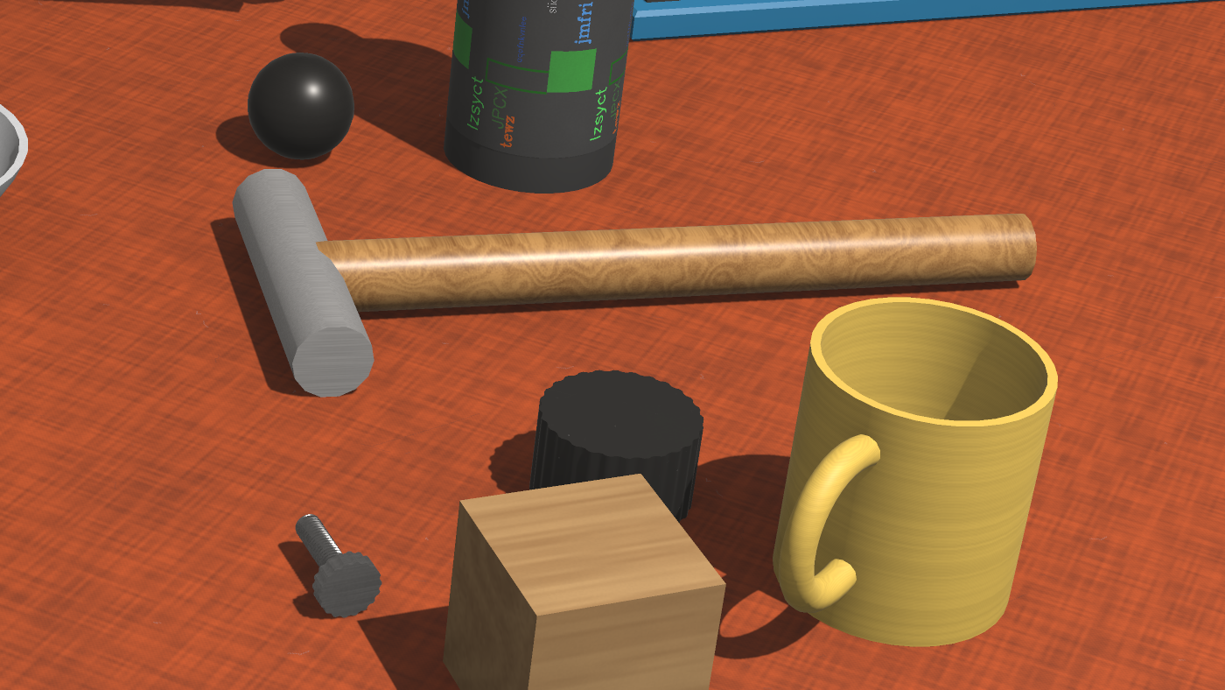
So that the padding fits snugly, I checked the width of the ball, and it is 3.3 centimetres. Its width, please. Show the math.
True size = 3.3 cm (as stated)
Answer: 3.3 cm
